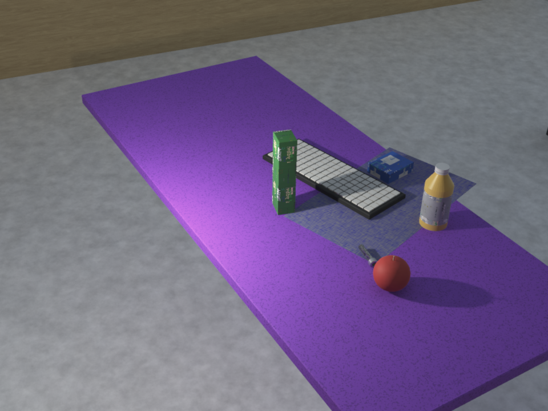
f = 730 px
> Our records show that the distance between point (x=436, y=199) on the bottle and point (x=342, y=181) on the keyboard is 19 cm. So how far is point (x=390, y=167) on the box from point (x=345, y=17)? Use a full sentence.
The vector from point (x=390, y=167) on the box to point (x=345, y=17) has a length of 239 cm.
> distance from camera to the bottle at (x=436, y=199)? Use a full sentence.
Along the camera's viewing axis, the bottle at (x=436, y=199) is 115 cm out.
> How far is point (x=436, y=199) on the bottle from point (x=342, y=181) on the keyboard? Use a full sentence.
Going straight from point (x=436, y=199) on the bottle to point (x=342, y=181) on the keyboard covers 19 cm.
